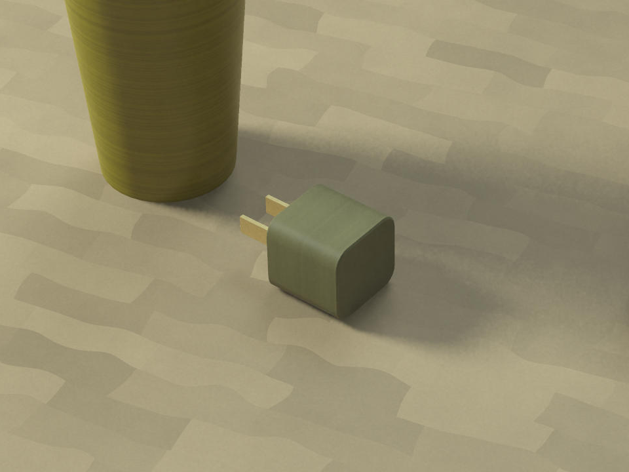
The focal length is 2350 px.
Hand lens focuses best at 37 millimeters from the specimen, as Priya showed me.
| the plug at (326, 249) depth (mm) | 713 |
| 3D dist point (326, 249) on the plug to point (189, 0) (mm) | 87 |
